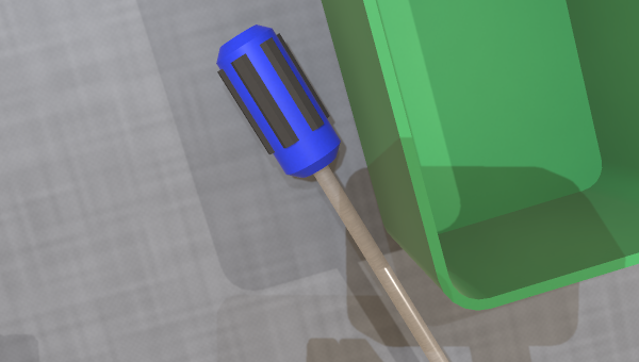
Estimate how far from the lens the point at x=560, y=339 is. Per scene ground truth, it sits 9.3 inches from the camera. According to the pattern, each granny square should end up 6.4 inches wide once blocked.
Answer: 9.3 inches
